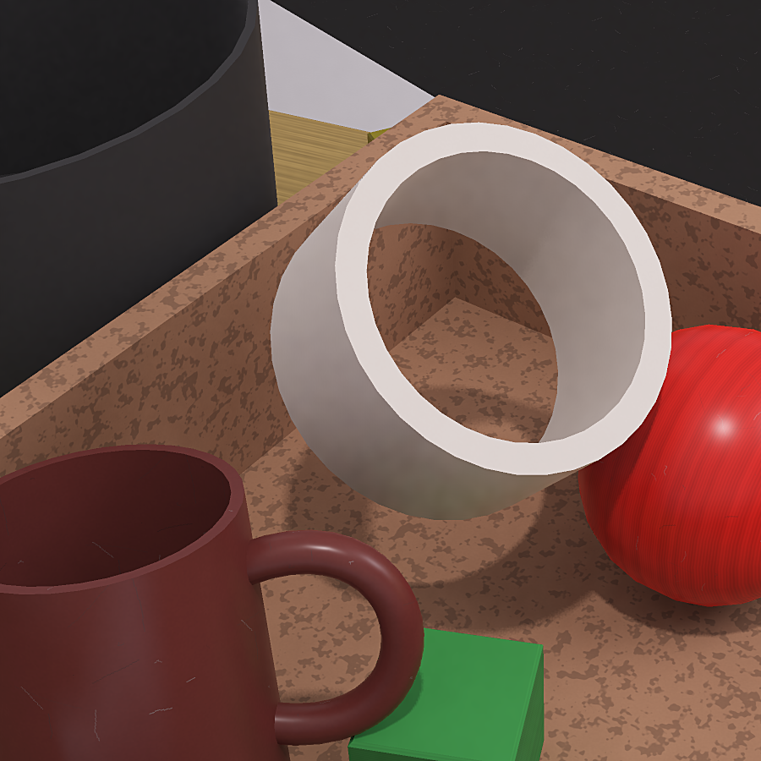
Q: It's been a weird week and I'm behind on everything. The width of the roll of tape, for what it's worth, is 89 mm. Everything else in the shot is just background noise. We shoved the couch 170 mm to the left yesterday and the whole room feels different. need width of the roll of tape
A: 89 mm
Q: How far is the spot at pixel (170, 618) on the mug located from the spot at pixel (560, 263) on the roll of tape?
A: 156 mm
